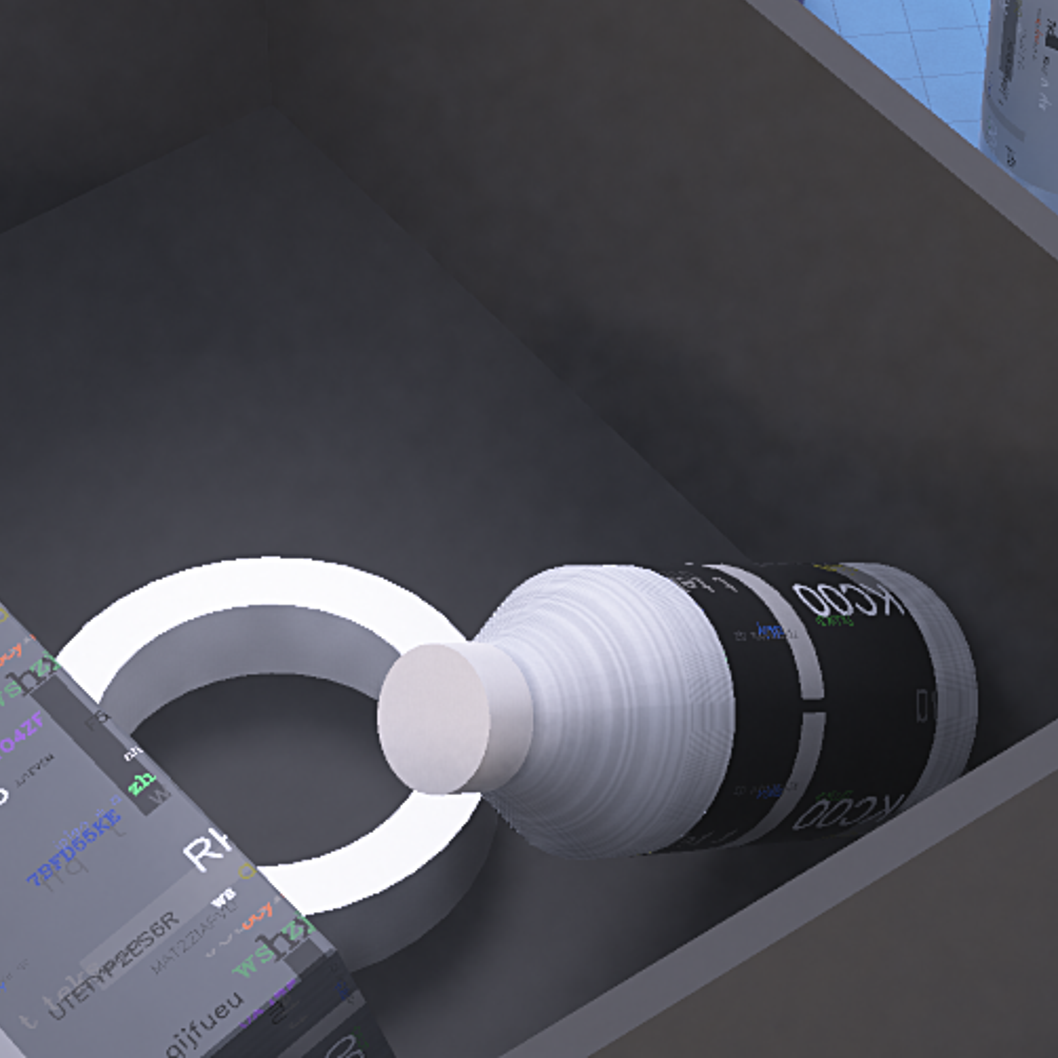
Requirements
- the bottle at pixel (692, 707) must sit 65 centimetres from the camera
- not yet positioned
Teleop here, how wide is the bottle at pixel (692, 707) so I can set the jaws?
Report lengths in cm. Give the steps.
Distance from the camera ≈ 87.3 cm
Edge pixels: (675, 566), (679, 851)
Span in the image = √((679 - 675)² + (851 - 566)²) = 285 px
Focal length ≈ 4250 px
Real span = distance from the camera · span in the image / focal length = 87.3 · 285 / 4250 = 5.9 cm
